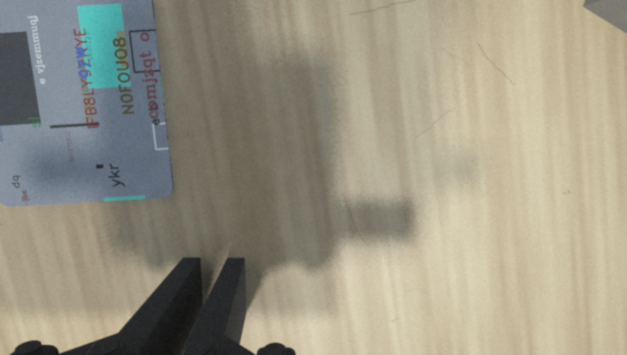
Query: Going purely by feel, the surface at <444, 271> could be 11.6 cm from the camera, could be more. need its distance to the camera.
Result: 14.3 cm.
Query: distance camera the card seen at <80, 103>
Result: 13.3 cm.
